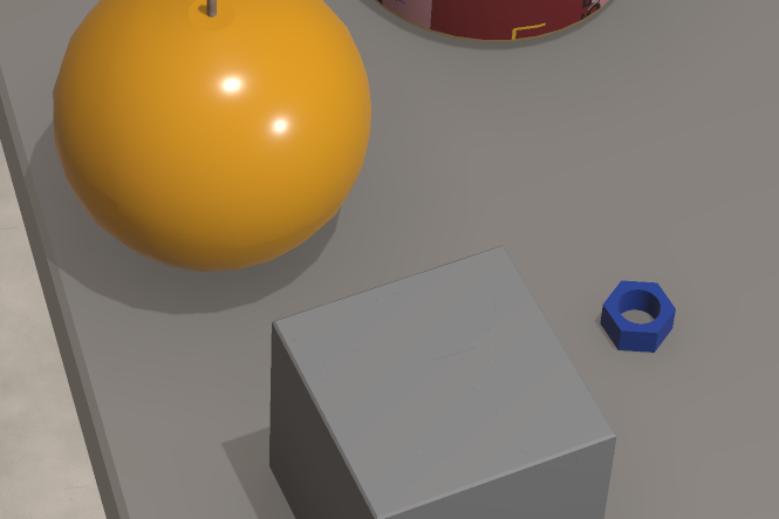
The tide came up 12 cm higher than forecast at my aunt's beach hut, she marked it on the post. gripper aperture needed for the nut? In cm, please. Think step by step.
Depth ≈ 81.3 cm
Endpoints: (602, 313), (674, 319)
Apparent size = √((674 - 602)² + (319 - 313)²) = 72 px
Focal length ≈ 3220 px
Real size = depth × apparent size / focal length = 81.3 × 72 / 3220 = 1.8 cm
